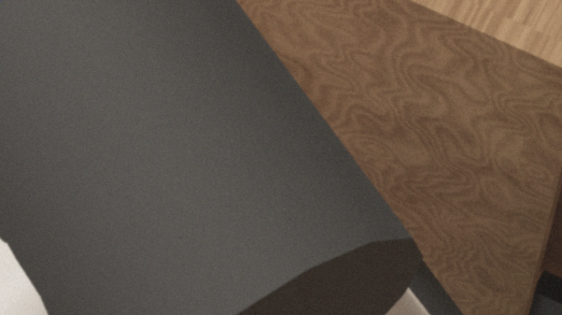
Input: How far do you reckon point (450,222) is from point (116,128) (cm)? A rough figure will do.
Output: 42 cm
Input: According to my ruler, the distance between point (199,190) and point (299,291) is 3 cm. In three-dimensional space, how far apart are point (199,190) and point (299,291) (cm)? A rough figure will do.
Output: 3 cm
